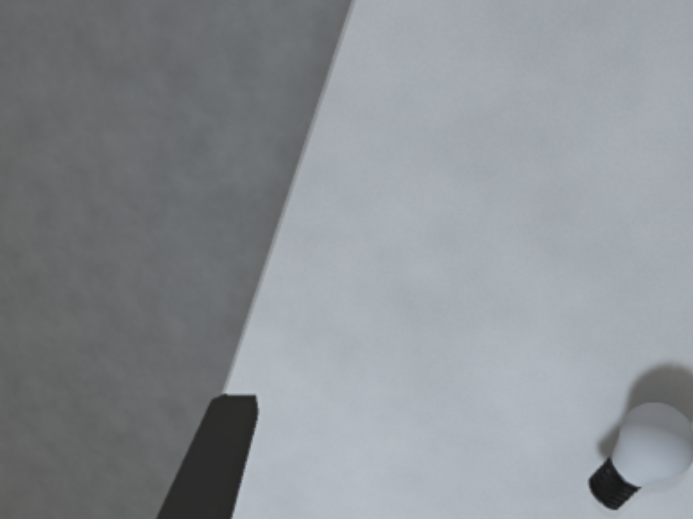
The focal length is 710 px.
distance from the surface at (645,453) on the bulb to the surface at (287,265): 14 cm.
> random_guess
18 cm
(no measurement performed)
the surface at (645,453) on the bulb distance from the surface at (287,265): 14 cm.
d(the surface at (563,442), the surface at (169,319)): 113 cm.
